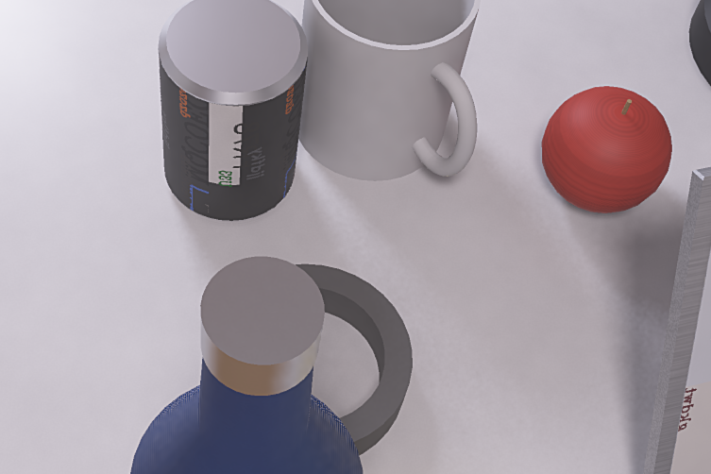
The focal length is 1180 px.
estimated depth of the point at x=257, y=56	57.6 centimetres
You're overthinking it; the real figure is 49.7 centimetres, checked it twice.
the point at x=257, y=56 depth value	49.7 centimetres
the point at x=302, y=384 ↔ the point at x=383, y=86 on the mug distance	28.7 centimetres
